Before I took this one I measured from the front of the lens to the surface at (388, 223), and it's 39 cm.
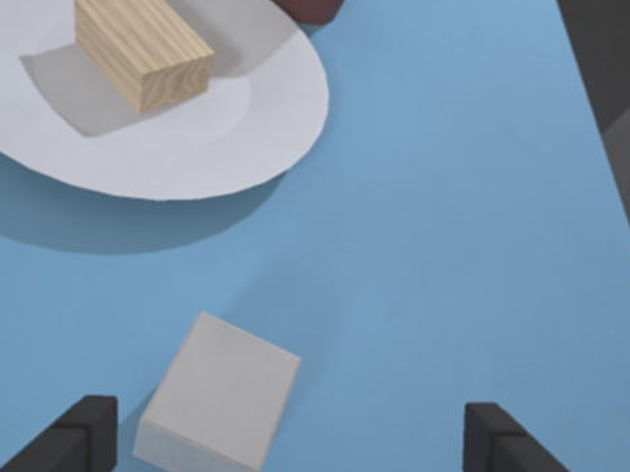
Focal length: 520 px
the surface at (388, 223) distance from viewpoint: 39 cm.
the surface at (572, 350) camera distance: 37.8 cm.
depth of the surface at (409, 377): 32.2 cm.
